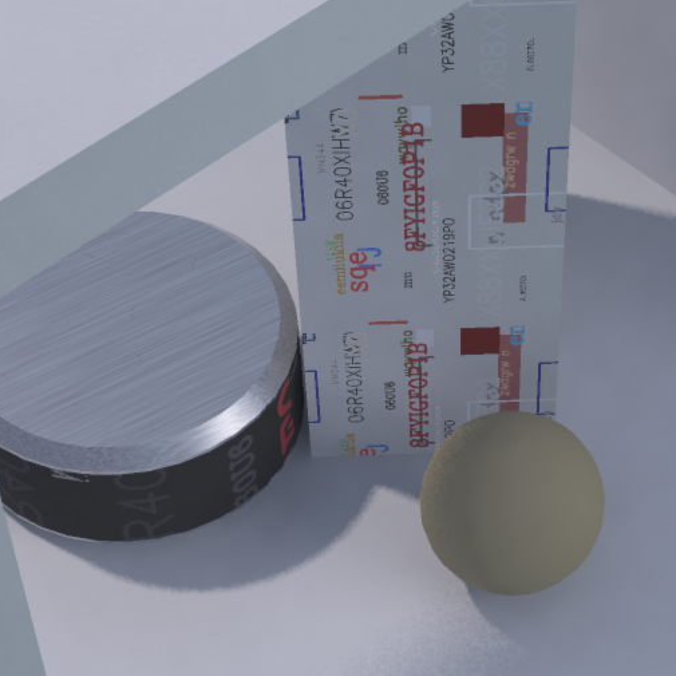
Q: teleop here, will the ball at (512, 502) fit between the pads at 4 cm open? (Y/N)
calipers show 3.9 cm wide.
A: Y
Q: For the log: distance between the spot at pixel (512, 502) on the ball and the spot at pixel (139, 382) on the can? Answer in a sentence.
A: I get 8.9 cm.
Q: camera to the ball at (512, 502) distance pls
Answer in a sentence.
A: It's 47.3 cm away.
